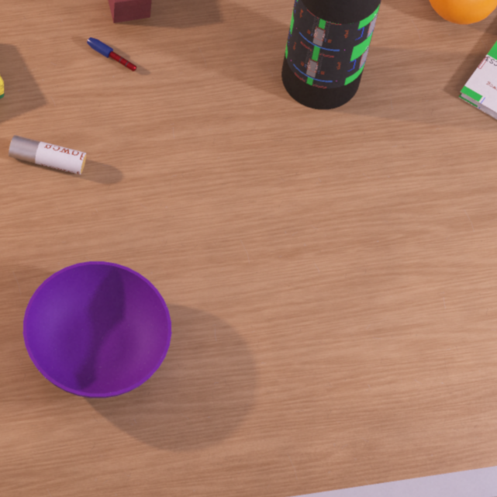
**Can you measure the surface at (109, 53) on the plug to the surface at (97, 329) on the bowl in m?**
about 0.29 m

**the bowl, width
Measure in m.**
about 0.13 m

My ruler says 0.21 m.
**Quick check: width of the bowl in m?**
0.21 m

